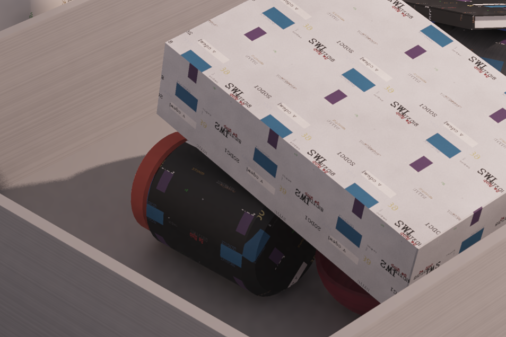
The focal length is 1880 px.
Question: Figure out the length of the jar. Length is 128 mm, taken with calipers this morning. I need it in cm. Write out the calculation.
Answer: Physical span ≈ 12.8 cm (from the question)
Answer: 12.8 cm
